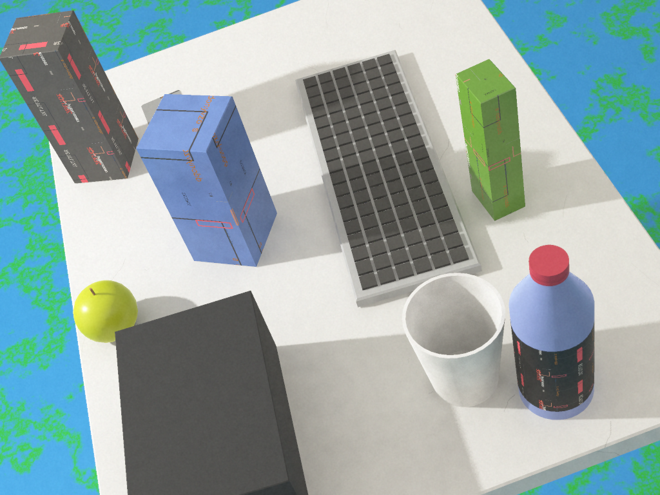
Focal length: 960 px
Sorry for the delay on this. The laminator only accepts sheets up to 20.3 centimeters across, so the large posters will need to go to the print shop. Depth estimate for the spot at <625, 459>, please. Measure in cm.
170.6 cm
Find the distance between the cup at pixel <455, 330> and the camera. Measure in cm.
89.3 cm
